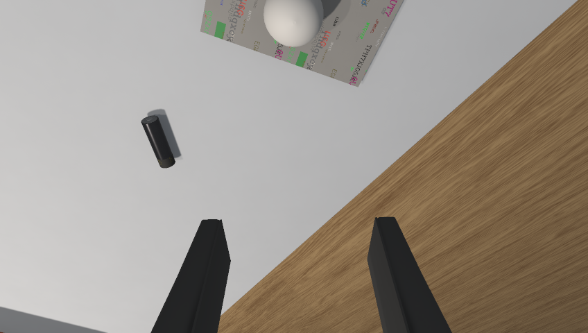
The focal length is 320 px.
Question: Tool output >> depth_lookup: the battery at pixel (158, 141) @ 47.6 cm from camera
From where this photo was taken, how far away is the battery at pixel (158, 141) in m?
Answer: 0.476 m

